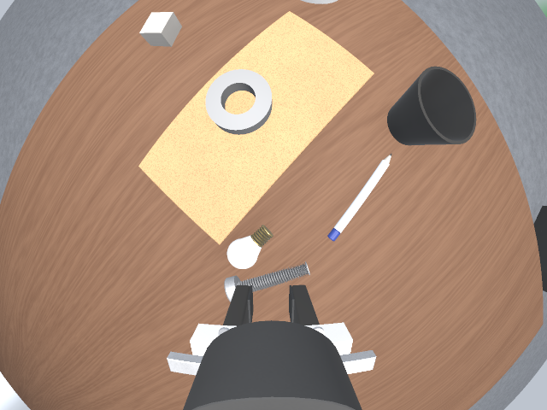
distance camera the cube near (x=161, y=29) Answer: 201 mm
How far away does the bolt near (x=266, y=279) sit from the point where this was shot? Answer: 238 mm
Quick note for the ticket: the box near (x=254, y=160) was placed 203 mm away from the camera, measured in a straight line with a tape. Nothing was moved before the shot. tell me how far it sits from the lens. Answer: 203 mm
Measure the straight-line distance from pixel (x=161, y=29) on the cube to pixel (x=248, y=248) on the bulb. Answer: 258 mm
